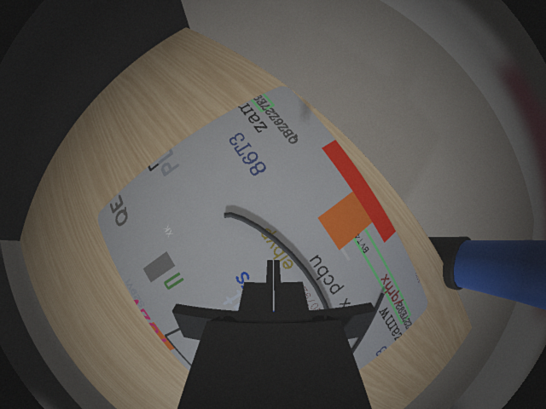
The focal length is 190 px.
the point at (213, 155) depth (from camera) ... 8 inches
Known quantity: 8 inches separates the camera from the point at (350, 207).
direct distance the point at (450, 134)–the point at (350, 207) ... 83 inches
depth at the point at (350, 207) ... 8 inches
